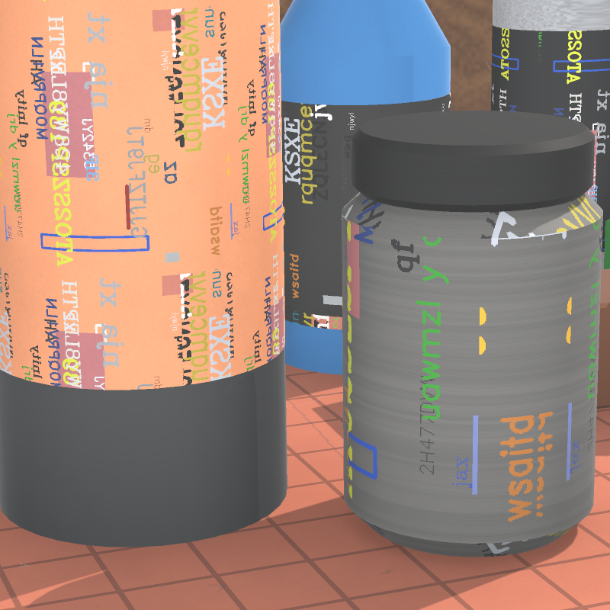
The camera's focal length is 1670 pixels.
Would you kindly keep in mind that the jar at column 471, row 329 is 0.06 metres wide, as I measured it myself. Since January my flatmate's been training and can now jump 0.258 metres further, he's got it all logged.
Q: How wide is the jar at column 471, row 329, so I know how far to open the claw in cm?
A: 6 centimeters
